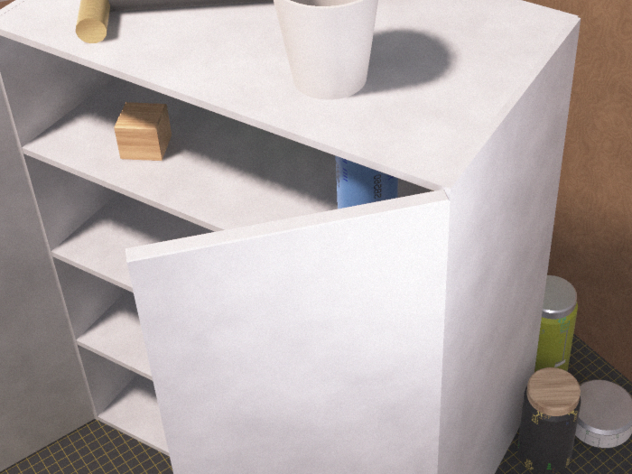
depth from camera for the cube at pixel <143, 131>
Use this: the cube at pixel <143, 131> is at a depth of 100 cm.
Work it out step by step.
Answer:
Depth = 100.0 cm (from the question)
So the depth is 100.0 cm.
